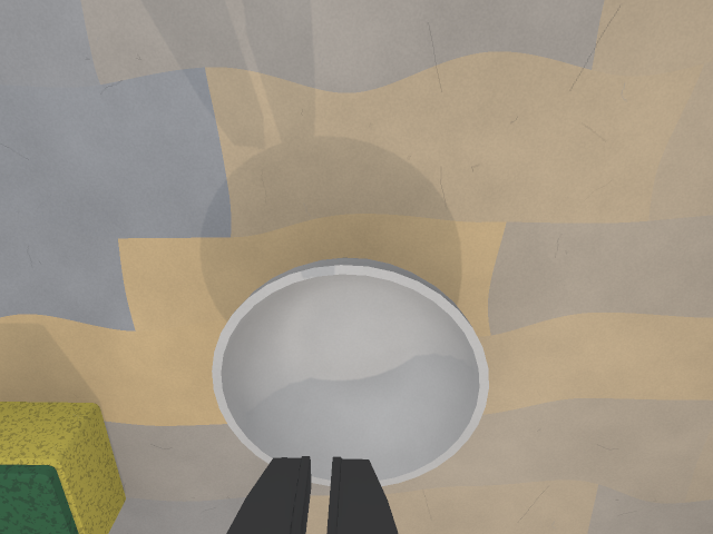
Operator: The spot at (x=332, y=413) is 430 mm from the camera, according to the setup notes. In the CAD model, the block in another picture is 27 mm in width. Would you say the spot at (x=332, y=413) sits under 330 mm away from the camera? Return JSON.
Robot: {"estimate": false}
